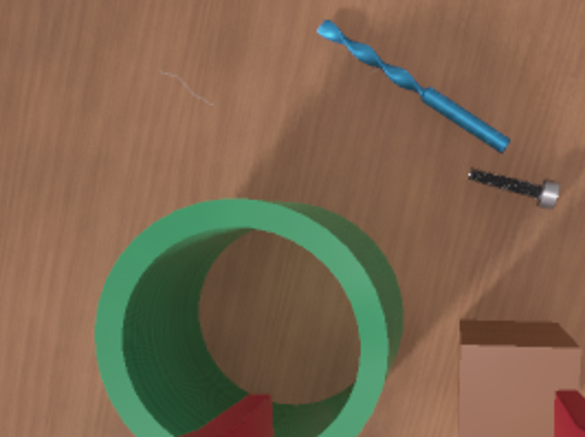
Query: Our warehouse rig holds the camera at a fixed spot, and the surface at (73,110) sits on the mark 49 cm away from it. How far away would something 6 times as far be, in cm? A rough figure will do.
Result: 294
